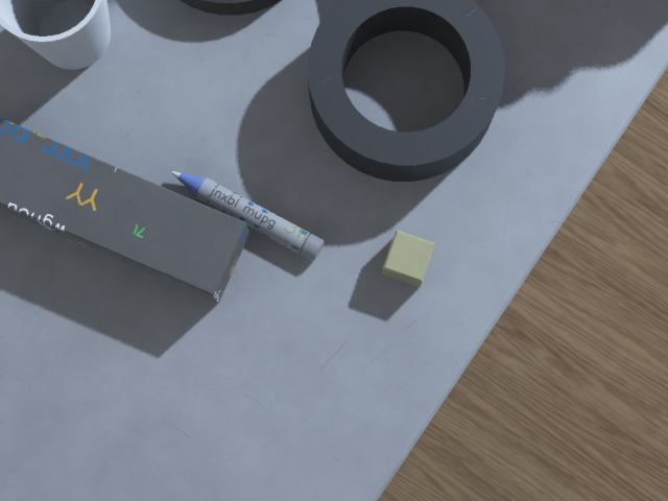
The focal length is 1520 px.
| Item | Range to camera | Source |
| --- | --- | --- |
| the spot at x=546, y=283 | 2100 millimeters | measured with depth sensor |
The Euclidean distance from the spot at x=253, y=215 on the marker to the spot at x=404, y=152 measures 119 millimeters.
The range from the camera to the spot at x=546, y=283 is 2100 millimeters.
